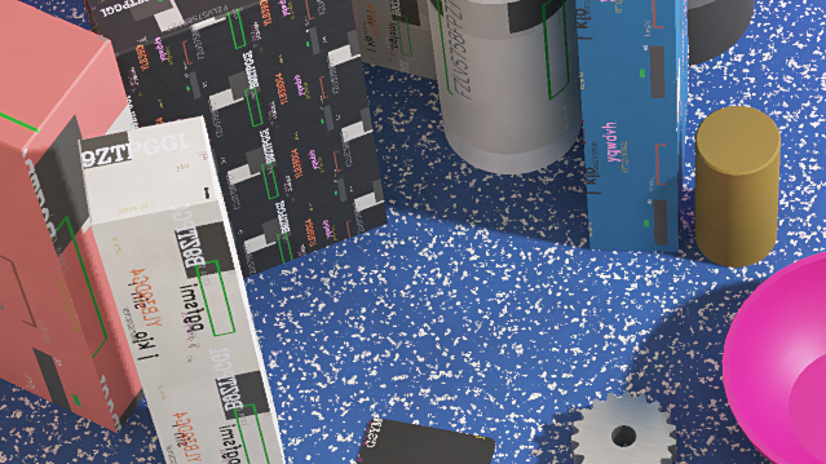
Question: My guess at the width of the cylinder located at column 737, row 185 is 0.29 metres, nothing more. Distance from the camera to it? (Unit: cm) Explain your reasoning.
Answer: True size: about 3.5 cm
Edge pixels: (694, 186), (778, 186)
Apparent size = 778 - 694 = 84 px
Focal length: about 2880 px
Depth = focal length * true size / apparent size = 2880 * 3.5 / 84 = 120.0 cm
